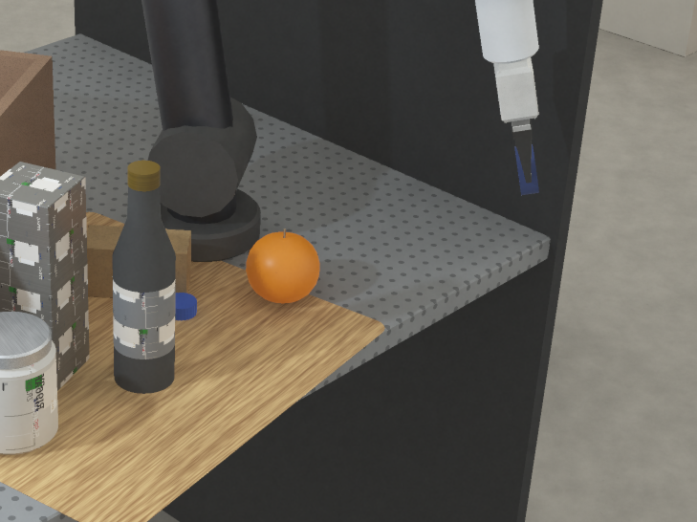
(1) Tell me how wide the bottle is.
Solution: about 0.06 metres
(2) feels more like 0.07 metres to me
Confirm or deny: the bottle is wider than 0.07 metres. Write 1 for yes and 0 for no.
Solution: 0
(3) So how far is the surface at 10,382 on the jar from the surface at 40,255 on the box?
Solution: about 0.13 metres
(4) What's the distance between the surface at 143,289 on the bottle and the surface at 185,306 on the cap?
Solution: about 0.18 metres
